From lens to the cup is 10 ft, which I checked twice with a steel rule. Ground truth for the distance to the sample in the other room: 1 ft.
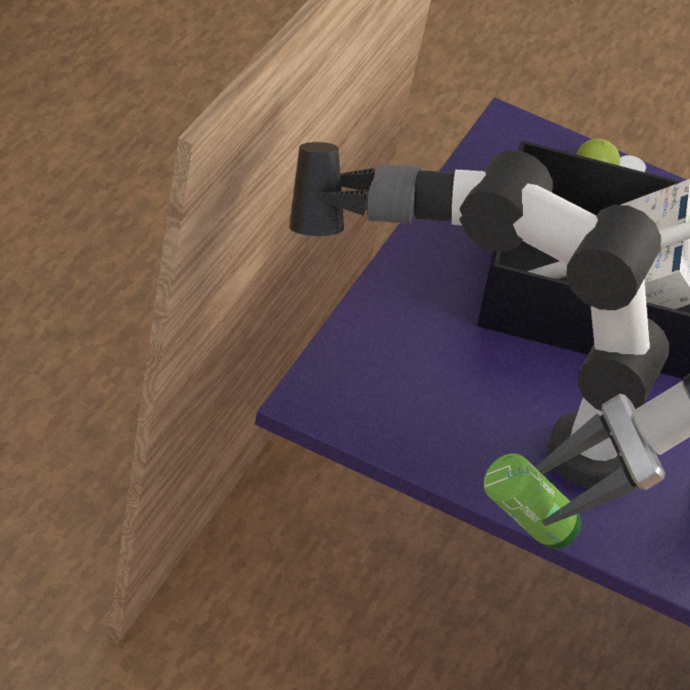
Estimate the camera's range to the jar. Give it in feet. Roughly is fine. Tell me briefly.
That's 9 ft.

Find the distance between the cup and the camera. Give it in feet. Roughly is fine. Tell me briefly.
10 ft, going by the figure you gave.

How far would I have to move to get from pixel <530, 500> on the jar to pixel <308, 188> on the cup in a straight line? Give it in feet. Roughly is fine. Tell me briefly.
I get 2 ft.

